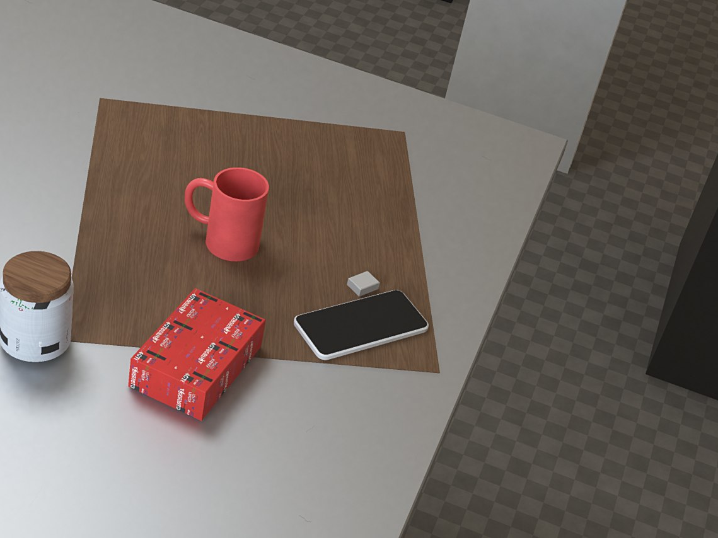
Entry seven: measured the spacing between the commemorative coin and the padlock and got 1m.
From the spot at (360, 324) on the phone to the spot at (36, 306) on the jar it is 0.39m.
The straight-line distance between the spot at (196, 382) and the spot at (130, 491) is 0.14m.
